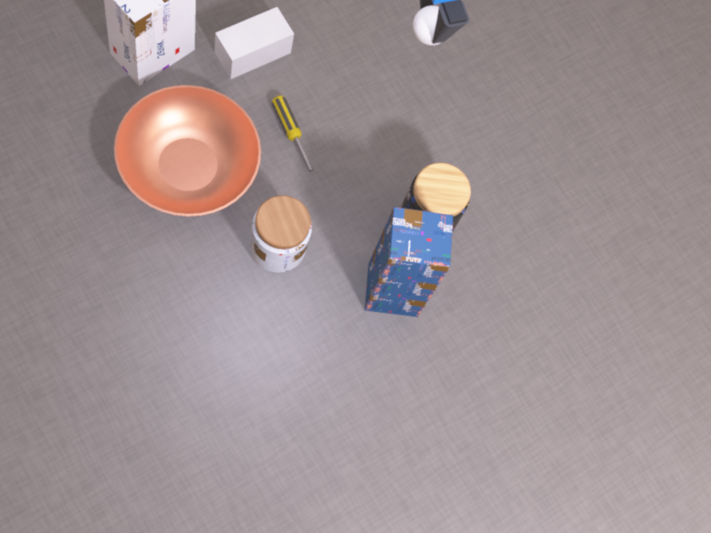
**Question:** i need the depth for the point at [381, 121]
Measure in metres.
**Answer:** 1.59 metres

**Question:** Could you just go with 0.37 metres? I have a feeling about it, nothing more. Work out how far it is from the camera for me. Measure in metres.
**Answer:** 1.59 metres

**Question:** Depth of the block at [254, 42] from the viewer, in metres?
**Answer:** 1.54 metres

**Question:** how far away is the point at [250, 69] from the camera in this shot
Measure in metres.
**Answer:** 1.58 metres

